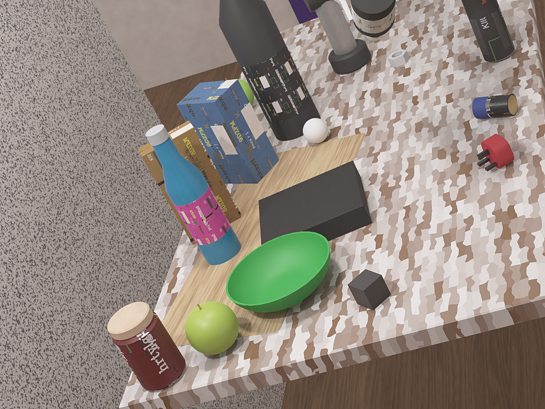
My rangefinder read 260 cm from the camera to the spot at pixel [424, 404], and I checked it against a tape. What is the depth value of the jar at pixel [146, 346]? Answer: around 147 cm
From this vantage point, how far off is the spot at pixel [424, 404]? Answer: 260 cm
